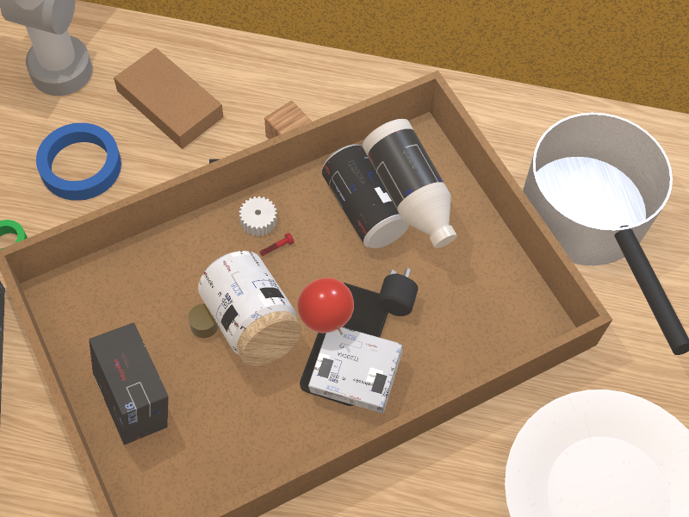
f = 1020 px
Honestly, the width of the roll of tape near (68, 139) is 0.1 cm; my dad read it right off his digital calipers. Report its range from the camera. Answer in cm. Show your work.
0.1 cm can't be right, so I'll go by the picture.
True span ≈ 10.2 cm
Edges: (39, 173), (117, 150)
Span in pixels = √((117 − 39)² + (173 − 150)²) = 81 px
Depth = focal length × true span ÷ span in pixels = 1020 × 10.2 ÷ 81 = 128.4 cm
